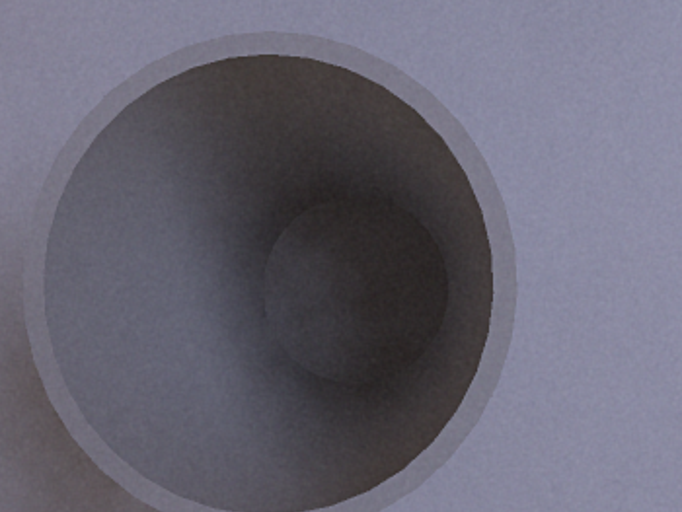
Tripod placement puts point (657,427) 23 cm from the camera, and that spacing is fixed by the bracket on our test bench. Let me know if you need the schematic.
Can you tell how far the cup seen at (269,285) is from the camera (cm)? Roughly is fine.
24 cm
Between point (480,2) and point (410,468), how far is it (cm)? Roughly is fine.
14 cm
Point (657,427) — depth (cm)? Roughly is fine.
23 cm
